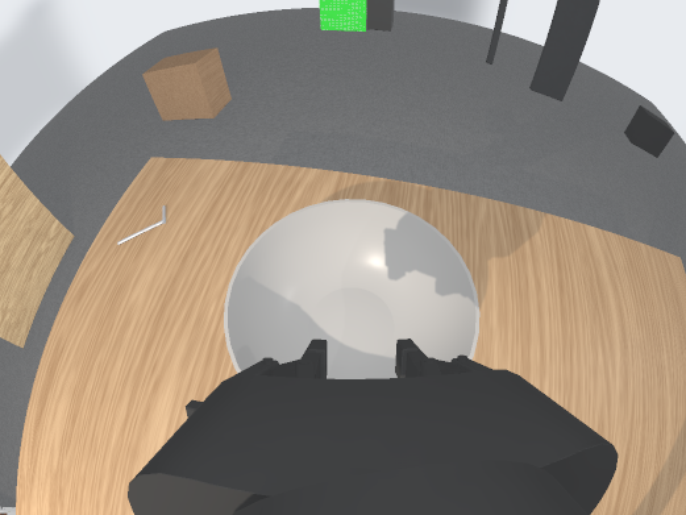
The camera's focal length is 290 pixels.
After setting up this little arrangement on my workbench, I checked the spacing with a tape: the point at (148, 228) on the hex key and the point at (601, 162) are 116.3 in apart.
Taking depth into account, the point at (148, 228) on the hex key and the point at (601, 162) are 116.3 in apart.
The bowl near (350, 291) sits 13.4 in from the camera.
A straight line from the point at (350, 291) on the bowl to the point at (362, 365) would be 3.5 in long.
